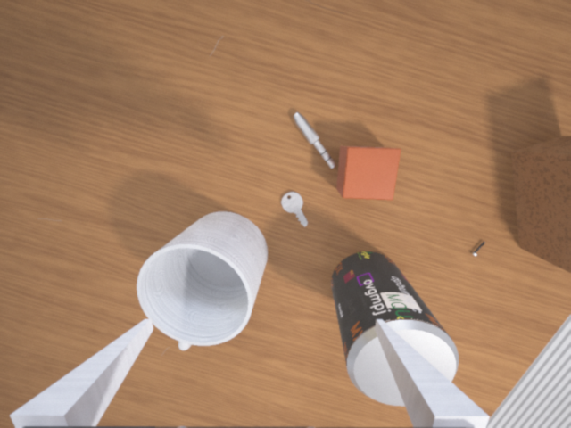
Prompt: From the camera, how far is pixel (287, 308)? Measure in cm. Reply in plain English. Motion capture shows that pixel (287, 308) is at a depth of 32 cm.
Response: From what you told me, 32 cm.

